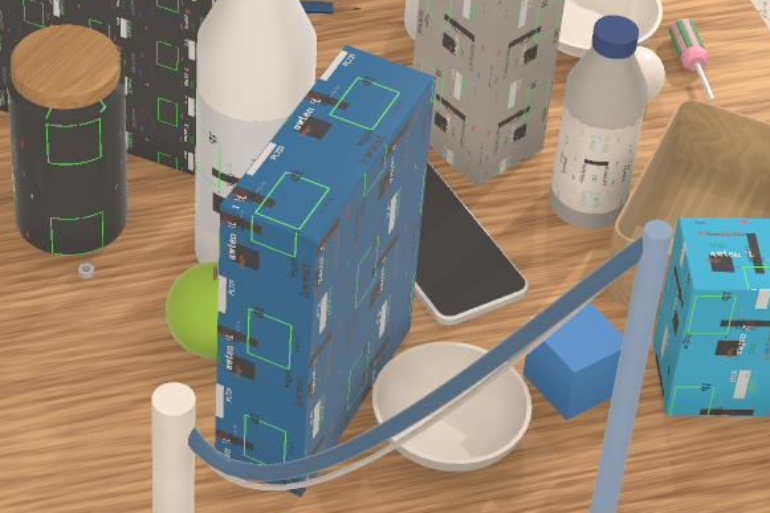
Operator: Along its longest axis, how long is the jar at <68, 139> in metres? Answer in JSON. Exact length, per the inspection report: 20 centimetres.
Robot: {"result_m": 0.2}
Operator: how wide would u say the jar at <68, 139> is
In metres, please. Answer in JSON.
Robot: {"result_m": 0.09}
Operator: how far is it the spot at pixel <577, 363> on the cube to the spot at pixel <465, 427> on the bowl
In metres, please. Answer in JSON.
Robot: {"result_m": 0.1}
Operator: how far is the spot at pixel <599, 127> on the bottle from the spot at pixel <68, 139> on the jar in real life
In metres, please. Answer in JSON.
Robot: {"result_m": 0.45}
